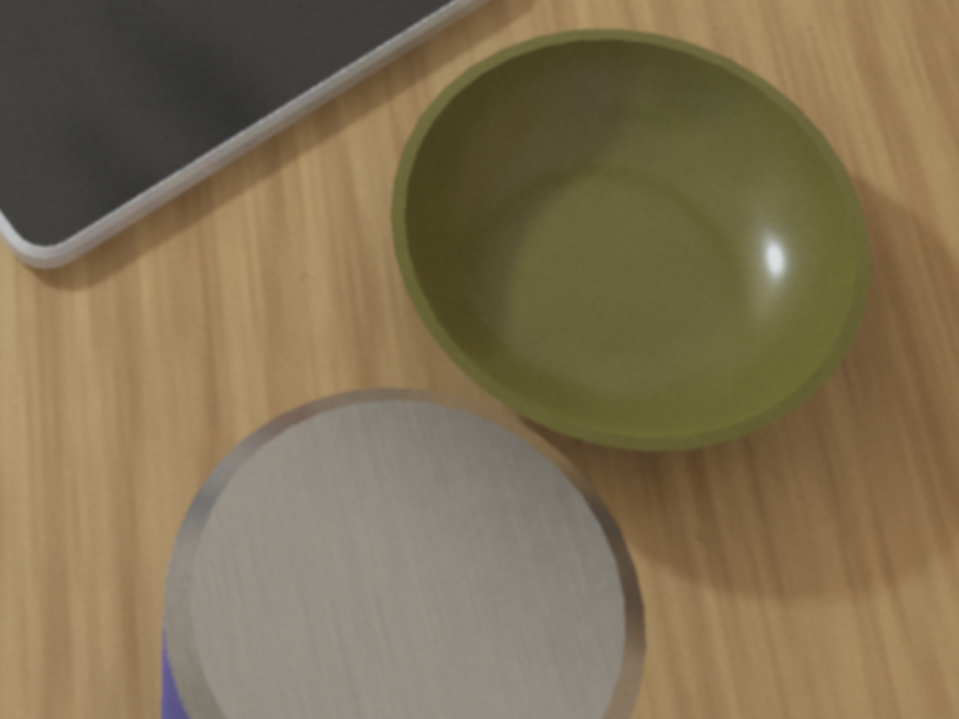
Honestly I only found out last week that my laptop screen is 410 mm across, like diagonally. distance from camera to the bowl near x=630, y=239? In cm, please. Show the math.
Physical size: about 10.3 cm
Edges: (397, 167), (864, 311)
Size in the image = sqrt((864 - 397)^2 + (311 - 167)^2) = 489 px
Focal length: about 2050 px
Depth = focal length * physical size / size in the image = 2050 * 10.3 / 489 = 43.2 cm
